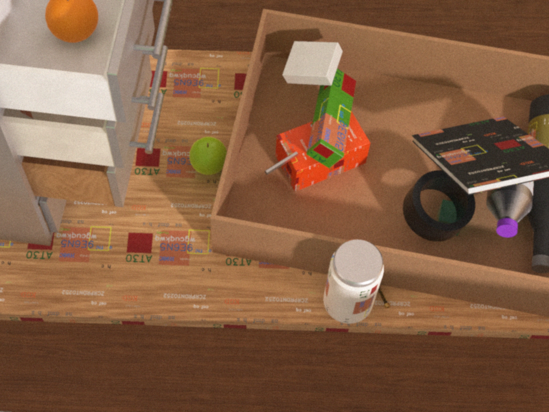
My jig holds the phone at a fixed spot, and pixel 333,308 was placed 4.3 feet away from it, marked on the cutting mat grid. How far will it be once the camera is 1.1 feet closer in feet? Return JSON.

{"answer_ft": 3.2}

